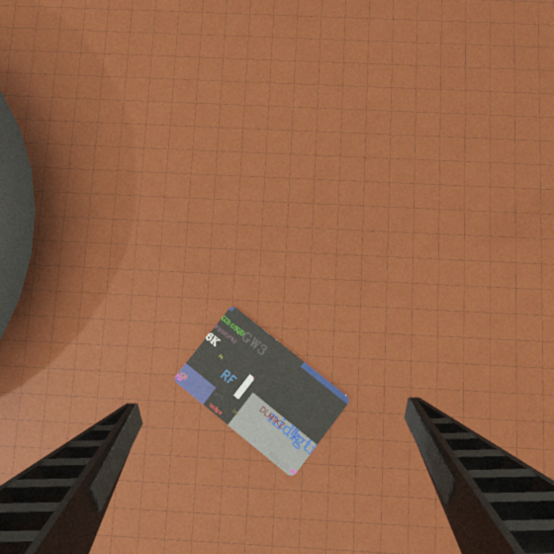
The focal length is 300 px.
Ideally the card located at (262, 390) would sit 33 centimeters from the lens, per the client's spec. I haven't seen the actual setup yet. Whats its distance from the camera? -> I'd estimate 17.1 centimeters.
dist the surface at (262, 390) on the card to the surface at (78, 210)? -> That's roughly 15.2 centimeters.
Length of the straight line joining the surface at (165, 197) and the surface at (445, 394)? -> ~19.8 centimeters
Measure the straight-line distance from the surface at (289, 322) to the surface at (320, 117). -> Somewhere around 12.4 centimeters.
